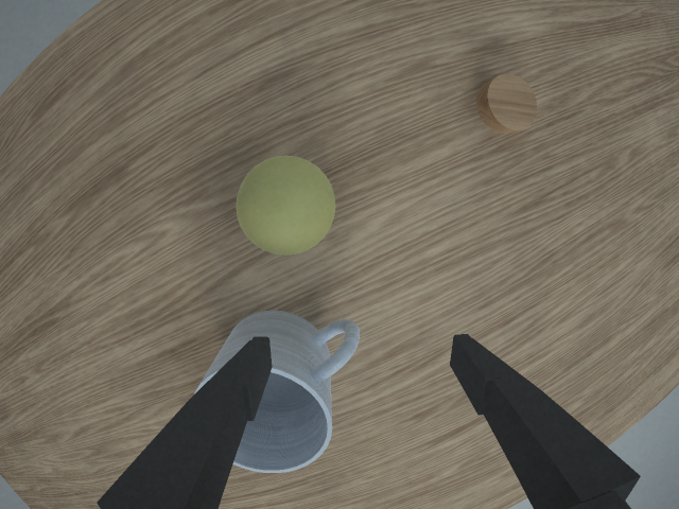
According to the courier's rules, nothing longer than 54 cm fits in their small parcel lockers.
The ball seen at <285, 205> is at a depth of 19.4 cm.
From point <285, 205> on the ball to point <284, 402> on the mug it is 18.8 cm.
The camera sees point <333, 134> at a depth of 25 cm.
